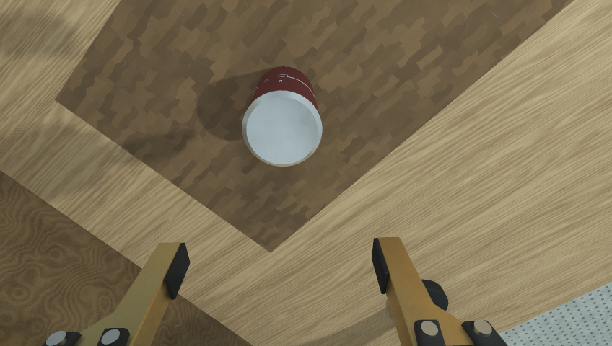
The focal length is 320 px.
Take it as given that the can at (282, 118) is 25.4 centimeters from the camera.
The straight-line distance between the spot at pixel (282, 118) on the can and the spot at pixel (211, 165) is 18.5 centimeters.
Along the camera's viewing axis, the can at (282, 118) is 25.4 centimeters out.
